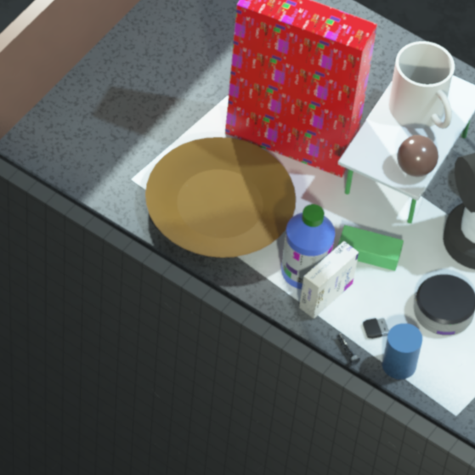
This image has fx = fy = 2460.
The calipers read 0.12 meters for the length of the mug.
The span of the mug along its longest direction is 0.12 meters.
